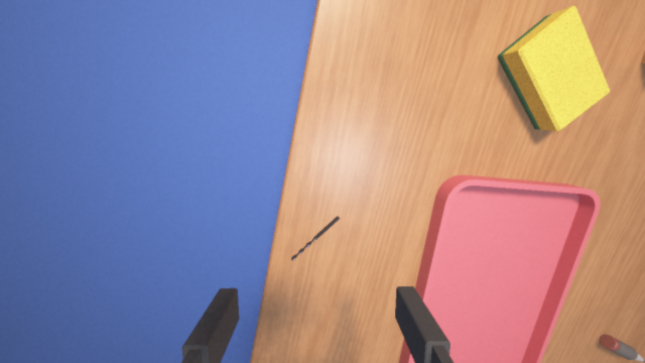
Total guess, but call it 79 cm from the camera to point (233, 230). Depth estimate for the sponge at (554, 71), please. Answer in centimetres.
22.9 centimetres

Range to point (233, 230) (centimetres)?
90.3 centimetres

